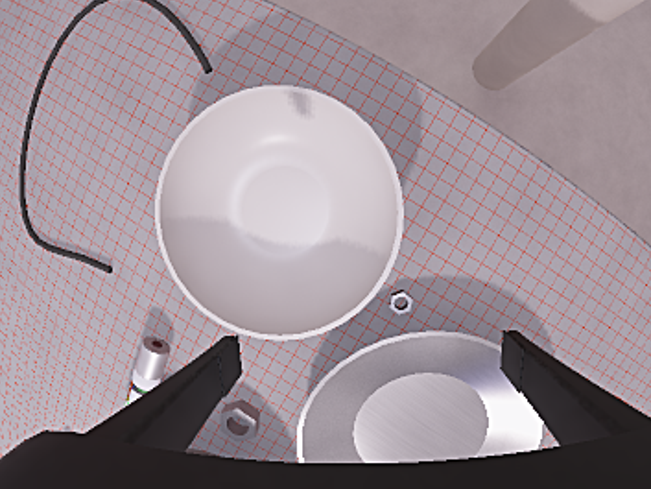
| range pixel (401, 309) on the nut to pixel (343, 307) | 1.8 inches |
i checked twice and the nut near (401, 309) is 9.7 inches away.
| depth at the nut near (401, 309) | 9.7 inches |
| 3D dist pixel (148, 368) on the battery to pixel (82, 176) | 5.4 inches |
